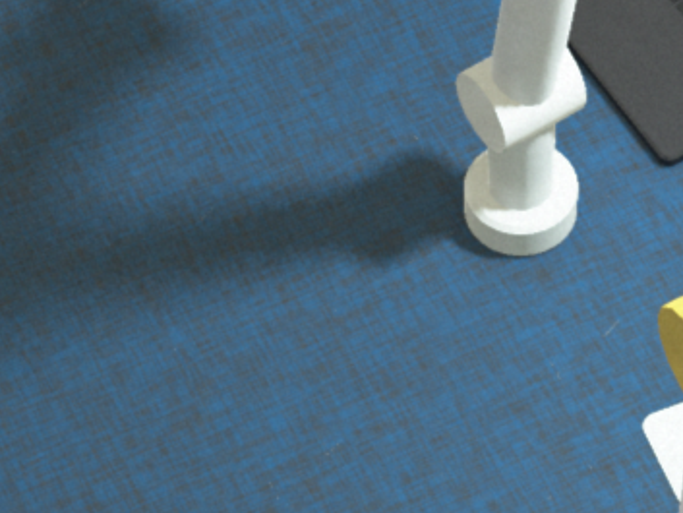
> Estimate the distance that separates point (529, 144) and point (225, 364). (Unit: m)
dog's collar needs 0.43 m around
0.26 m
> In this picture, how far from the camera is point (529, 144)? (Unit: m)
2.52 m
